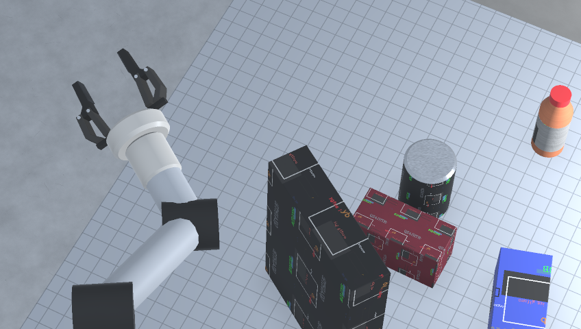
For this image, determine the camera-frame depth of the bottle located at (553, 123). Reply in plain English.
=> Estimated at 248 centimetres.
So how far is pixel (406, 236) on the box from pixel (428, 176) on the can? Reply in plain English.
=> About 9 centimetres, straight-line.
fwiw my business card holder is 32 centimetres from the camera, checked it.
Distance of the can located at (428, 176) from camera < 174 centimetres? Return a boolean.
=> false
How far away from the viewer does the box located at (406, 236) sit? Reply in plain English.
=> About 239 centimetres.
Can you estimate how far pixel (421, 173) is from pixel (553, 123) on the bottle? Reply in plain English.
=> Approximately 22 centimetres.
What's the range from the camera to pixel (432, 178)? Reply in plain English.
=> The camera is 240 centimetres from pixel (432, 178).
